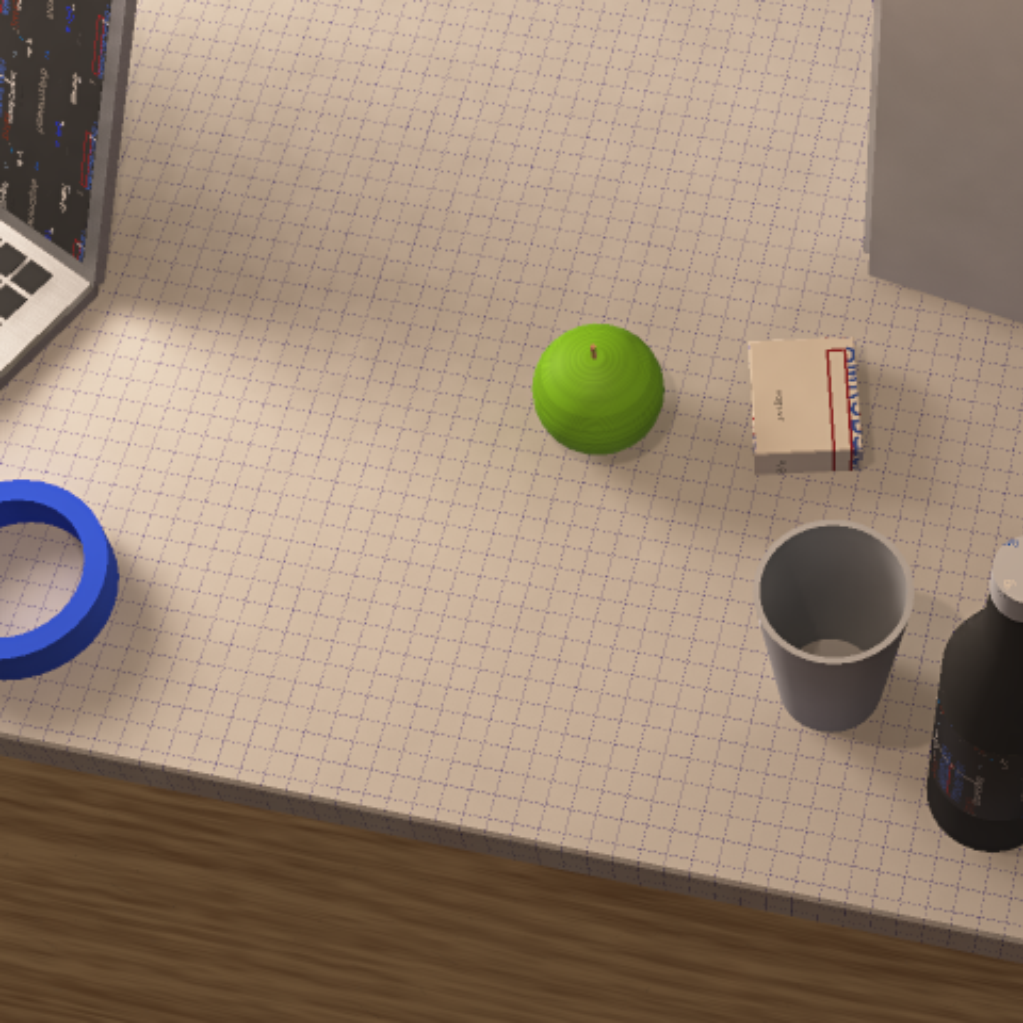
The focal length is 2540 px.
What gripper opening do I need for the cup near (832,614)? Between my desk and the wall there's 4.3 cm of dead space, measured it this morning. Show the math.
Distance ≈ 114.0 cm
Endpoints: (765, 643), (911, 603)
Apparent span = √((911 − 765)² + (643 − 603)²) = 151 px
True span = distance × apparent span / focal length = 114.0 × 151 / 2540 = 6.8 cm
